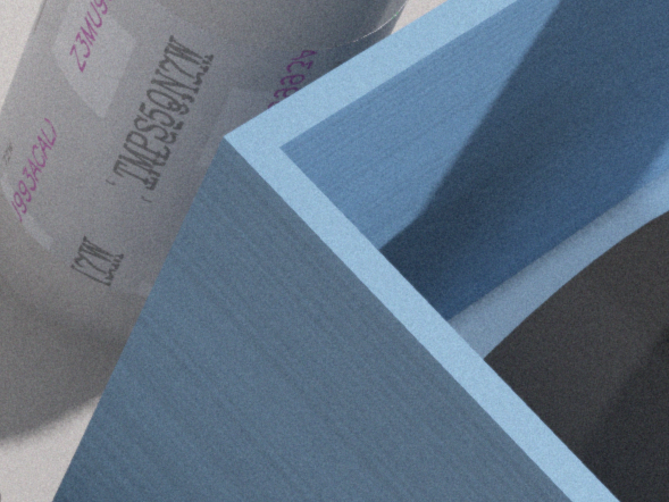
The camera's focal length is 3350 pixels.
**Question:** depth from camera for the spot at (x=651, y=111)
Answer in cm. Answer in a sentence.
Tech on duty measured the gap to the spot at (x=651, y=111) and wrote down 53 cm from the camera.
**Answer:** The spot at (x=651, y=111) sits 53 cm from the camera.

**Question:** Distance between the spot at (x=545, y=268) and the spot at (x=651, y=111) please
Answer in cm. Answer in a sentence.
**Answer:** A string stretched from the spot at (x=545, y=268) to the spot at (x=651, y=111) would measure 3.6 cm.

